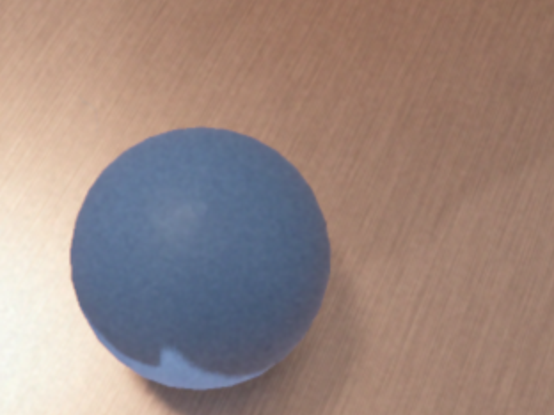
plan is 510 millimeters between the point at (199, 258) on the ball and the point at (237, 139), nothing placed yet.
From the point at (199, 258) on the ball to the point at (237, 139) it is 30 millimeters.
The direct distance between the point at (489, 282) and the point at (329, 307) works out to 41 millimeters.
